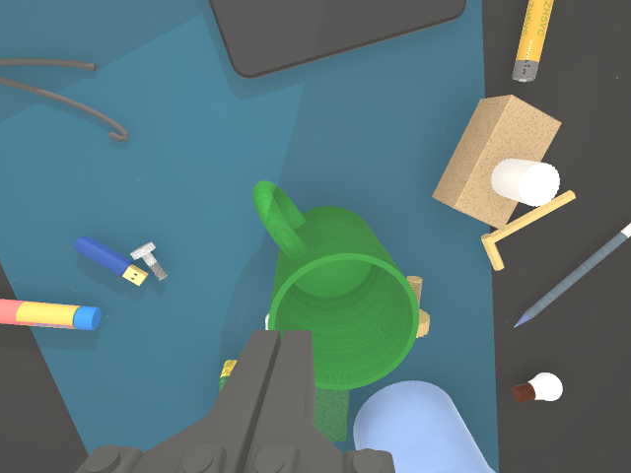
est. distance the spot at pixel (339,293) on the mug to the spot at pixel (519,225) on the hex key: 5.5 inches.
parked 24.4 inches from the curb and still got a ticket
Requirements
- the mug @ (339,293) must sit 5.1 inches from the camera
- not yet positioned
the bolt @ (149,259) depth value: 10 inches.
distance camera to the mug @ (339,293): 10.8 inches.
